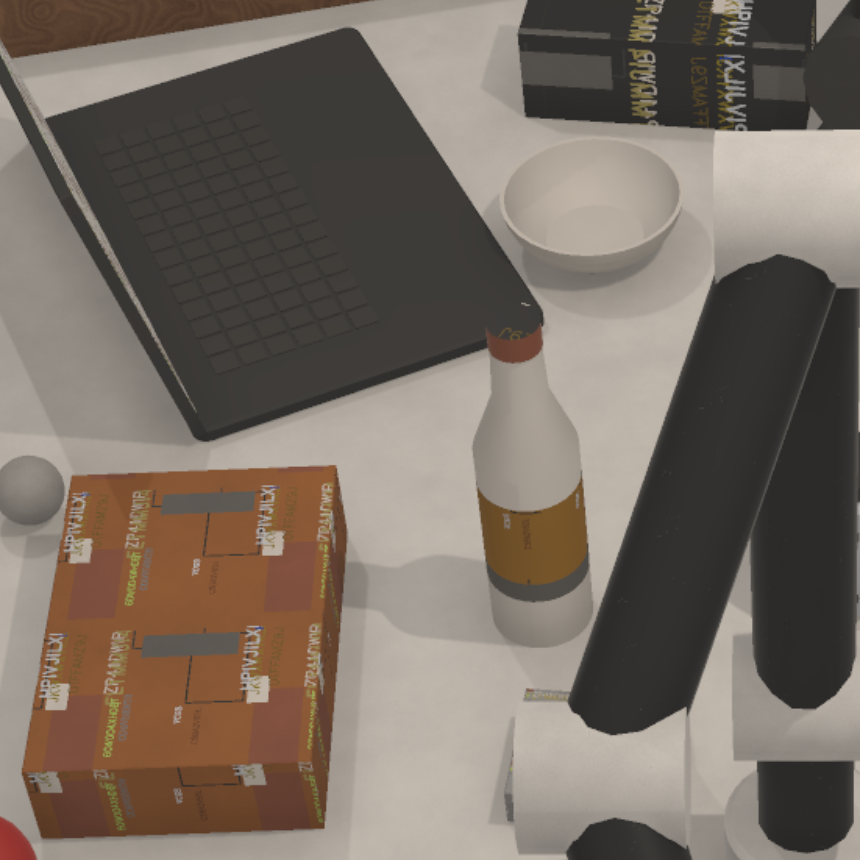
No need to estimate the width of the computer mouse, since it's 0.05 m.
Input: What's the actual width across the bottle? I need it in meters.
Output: I'd say 0.06 m.
